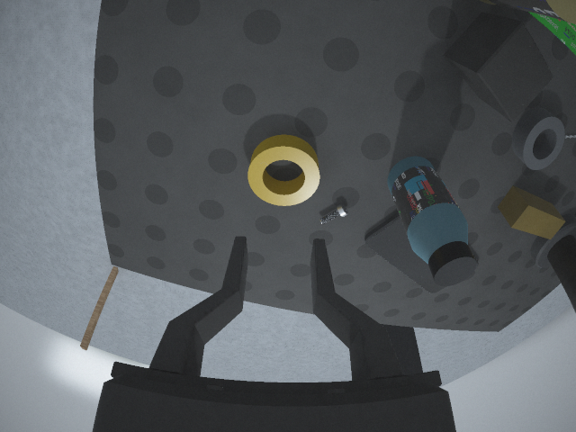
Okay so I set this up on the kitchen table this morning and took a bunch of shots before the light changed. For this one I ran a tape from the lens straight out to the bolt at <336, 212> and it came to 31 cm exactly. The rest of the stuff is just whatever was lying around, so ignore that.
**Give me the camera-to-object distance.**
31 cm

